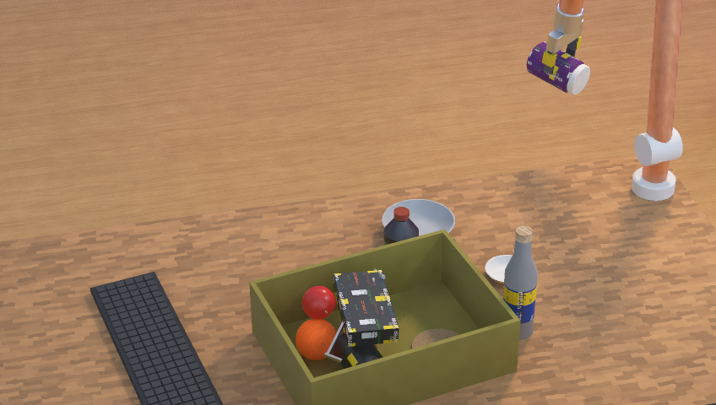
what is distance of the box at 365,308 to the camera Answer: Approximately 2.67m.
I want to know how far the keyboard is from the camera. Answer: Approximately 2.74m.
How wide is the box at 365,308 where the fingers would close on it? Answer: Approximately 0.1m.
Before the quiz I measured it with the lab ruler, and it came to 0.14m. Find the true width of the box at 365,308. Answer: 0.14m.
